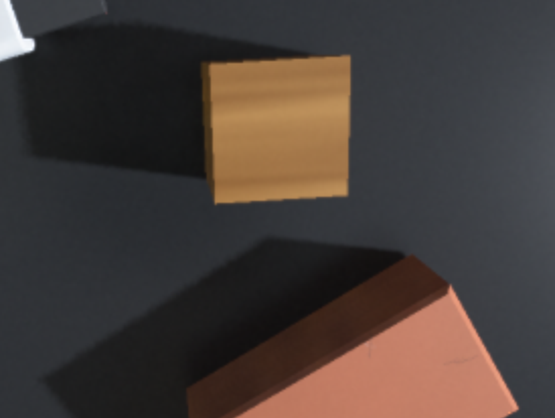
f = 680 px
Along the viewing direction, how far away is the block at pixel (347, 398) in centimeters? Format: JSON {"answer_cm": 15.2}
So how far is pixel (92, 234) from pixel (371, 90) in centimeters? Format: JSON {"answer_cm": 7.2}
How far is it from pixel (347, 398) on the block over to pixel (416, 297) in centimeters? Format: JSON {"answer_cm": 2.7}
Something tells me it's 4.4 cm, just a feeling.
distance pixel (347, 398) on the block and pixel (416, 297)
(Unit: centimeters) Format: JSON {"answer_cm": 2.7}
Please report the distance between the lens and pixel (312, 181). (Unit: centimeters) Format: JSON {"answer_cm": 13.9}
